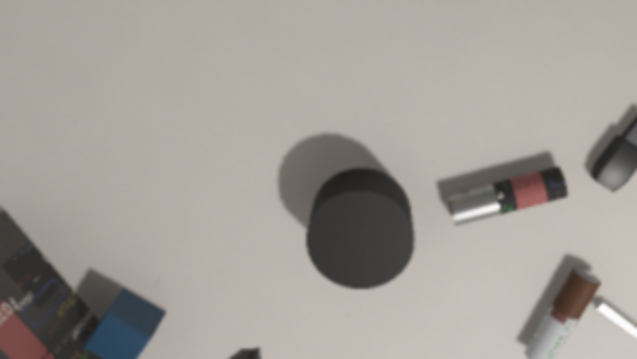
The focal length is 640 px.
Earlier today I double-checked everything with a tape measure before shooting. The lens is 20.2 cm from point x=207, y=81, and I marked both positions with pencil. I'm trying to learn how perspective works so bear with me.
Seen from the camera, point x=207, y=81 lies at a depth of 20.2 cm.
